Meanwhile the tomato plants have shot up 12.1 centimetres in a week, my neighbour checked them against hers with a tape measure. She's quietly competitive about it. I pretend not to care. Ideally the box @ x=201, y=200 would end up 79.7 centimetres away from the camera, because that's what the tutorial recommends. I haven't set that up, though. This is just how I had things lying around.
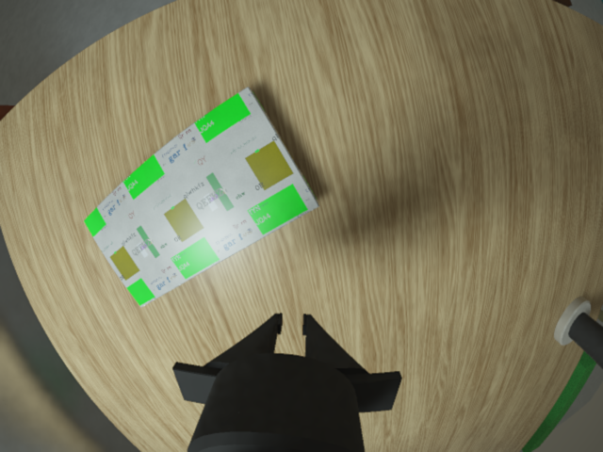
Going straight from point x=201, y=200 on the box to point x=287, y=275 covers 10.3 centimetres.
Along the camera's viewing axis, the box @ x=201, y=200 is 20.1 centimetres out.
